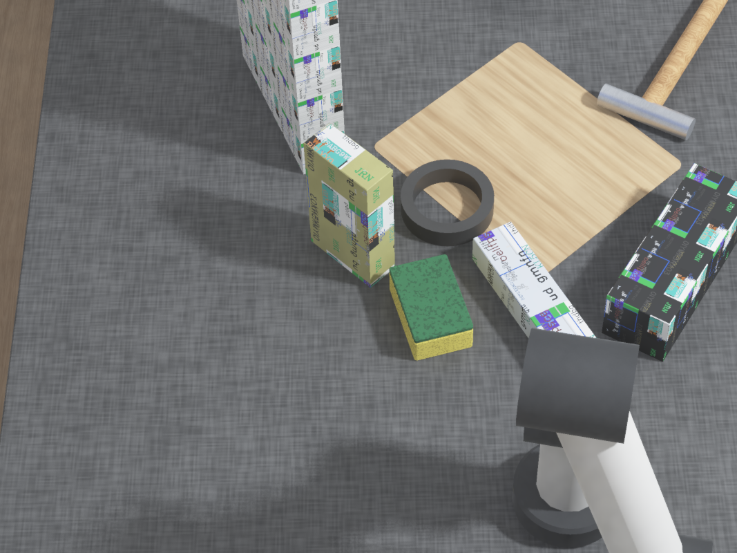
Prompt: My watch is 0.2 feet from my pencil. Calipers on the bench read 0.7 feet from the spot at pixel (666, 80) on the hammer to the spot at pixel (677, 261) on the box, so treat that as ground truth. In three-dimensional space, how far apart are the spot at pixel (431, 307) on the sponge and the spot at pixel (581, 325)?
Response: Approx. 0.4 feet.

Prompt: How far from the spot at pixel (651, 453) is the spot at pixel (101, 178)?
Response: Approx. 1.7 feet.

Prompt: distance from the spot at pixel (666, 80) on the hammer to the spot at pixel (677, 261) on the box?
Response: 0.7 feet.

